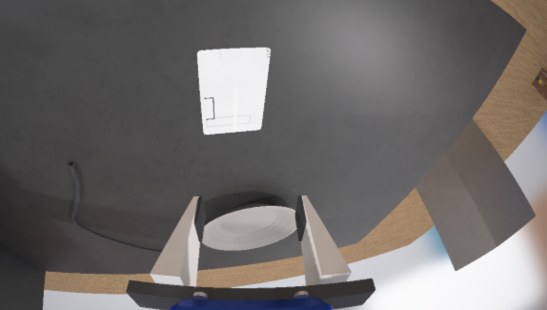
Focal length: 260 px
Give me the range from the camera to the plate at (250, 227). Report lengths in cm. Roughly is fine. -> 41 centimeters
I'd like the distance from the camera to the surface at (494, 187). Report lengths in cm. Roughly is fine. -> 122 centimeters
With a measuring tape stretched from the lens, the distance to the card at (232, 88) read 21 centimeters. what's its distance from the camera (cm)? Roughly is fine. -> 21 centimeters
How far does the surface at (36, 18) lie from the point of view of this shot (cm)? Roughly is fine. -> 11 centimeters
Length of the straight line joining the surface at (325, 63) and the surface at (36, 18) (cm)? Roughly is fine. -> 23 centimeters
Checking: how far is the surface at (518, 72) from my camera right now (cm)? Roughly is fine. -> 159 centimeters
